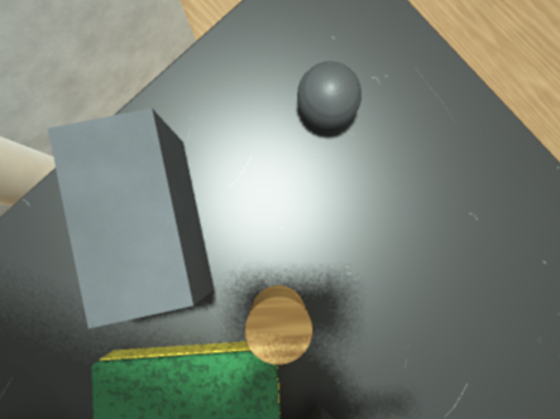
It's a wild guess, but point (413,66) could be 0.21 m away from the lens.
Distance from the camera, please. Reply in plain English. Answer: The distance from the camera to point (413,66) is 0.29 m.
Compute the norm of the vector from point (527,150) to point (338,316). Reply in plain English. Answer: Between point (527,150) and point (338,316), the distance is 0.17 m.
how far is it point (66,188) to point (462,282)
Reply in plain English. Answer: A straight line from point (66,188) to point (462,282) would be 0.24 m long.
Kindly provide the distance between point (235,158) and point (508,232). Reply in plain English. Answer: The straight-line distance between point (235,158) and point (508,232) is 0.19 m.
